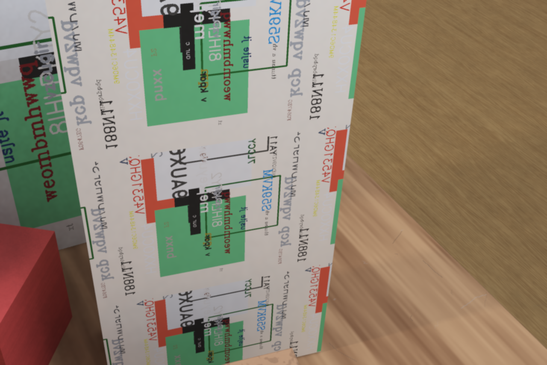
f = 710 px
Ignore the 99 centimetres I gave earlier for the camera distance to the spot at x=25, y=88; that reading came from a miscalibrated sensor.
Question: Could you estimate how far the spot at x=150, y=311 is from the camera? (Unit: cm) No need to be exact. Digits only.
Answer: 25

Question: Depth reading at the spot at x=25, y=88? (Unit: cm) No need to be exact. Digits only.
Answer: 28

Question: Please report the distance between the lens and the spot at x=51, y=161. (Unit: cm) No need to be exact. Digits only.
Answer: 31

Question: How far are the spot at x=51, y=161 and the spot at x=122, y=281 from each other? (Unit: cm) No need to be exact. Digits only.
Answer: 9

